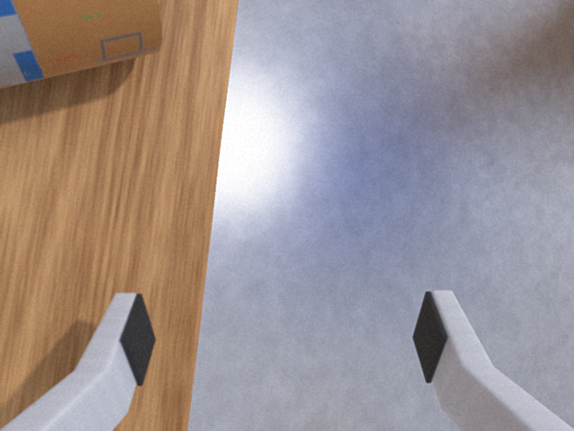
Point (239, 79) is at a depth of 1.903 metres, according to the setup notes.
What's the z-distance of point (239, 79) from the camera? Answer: 1.903 metres
